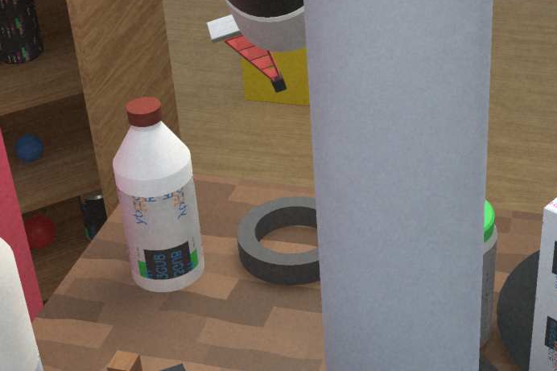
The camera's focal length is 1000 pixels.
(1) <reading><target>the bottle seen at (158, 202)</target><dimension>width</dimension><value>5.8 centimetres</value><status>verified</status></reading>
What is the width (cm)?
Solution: 5.8 centimetres.
